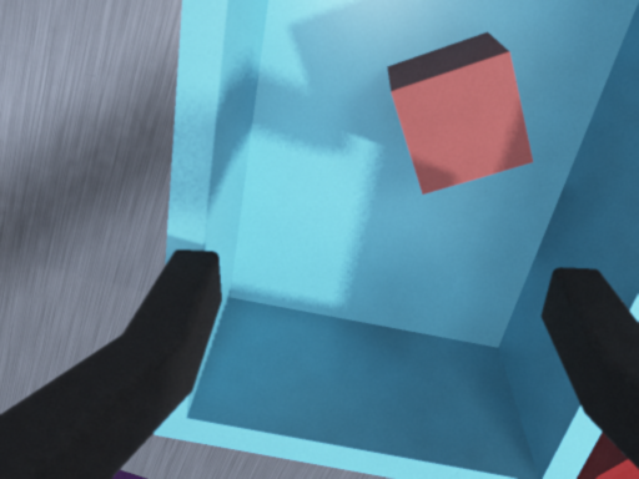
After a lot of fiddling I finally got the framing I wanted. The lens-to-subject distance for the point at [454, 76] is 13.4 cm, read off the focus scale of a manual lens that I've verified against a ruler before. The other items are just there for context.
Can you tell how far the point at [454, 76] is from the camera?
13.4 cm
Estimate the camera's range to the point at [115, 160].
18.2 cm
